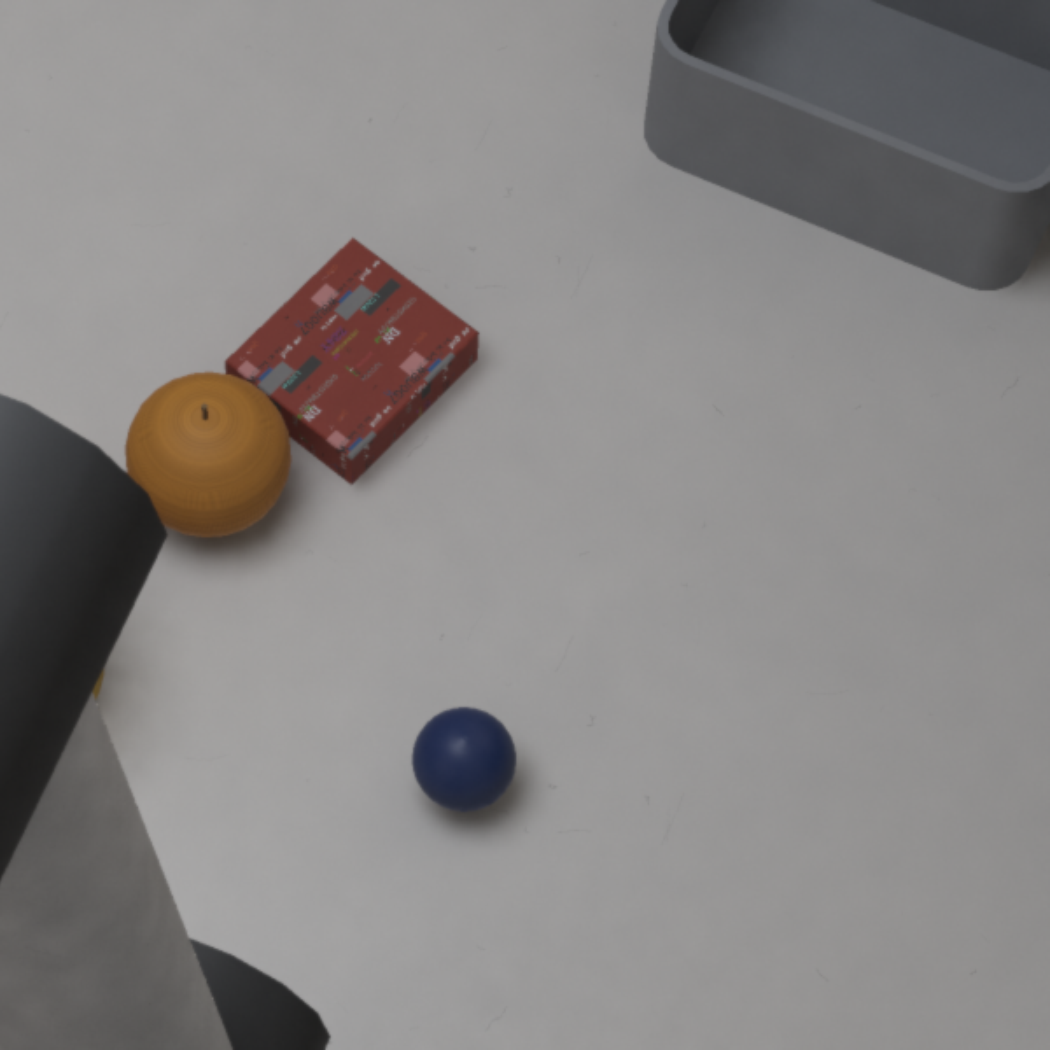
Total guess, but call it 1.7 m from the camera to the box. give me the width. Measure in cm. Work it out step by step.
Distance ≈ 153.4 cm
Edge pixels: (285, 425), (420, 290)
Size in the image = √((420 − 285)² + (425 − 290)²) = 191 px
Focal length ≈ 3540 px
Real size = distance × size in the image ÷ focal length = 153.4 × 191 ÷ 3540 = 8.3 cm
